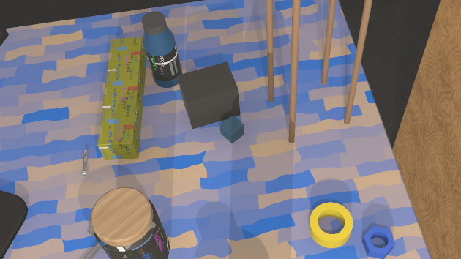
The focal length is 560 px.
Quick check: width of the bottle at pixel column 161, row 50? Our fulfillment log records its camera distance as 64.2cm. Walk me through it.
Depth ≈ 64.2 cm (your figure)
Edge pixels: (145, 53), (176, 45)
Size in pixels = √((176 − 145)² + (53 − 45)²) = 32 px
True size = depth × size in pixels ÷ focal length = 64.2 × 32 ÷ 560 = 3.7 cm
